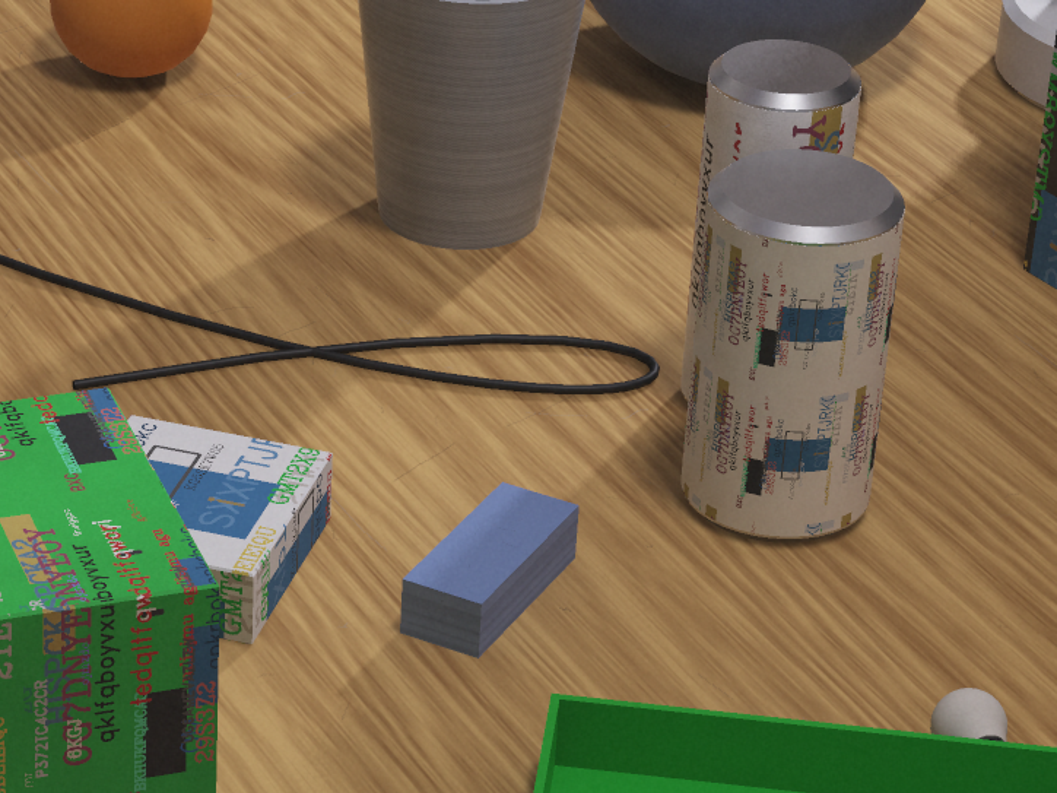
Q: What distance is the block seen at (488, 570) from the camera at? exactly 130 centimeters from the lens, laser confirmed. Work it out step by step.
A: Distance from the camera: about 130.0 cm (as stated)
So the depth is 130.0 cm.
